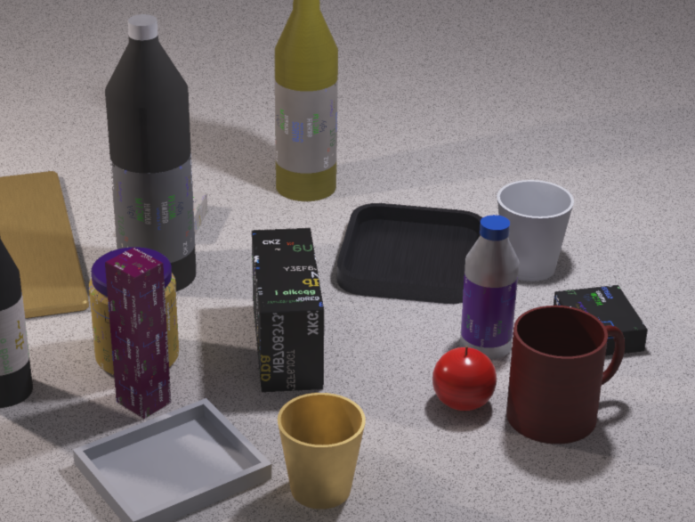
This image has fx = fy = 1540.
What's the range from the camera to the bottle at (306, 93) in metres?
1.82 m
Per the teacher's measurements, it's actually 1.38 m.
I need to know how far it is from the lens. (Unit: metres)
1.38 m
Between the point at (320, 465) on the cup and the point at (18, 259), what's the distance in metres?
0.41 m
